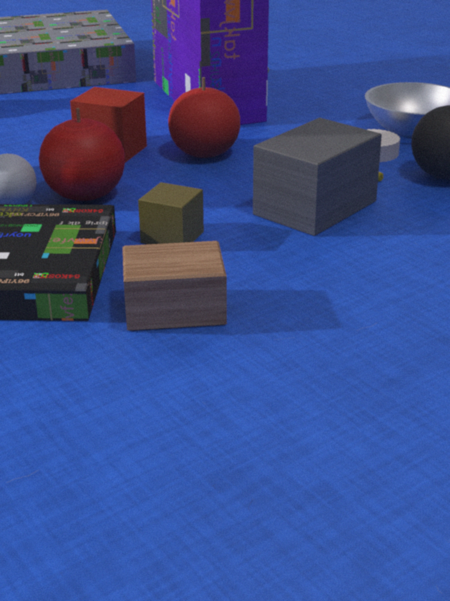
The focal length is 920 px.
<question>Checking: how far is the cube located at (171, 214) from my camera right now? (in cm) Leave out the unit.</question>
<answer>60.8</answer>
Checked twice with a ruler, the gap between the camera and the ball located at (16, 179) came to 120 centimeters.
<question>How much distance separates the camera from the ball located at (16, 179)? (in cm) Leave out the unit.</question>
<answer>120</answer>
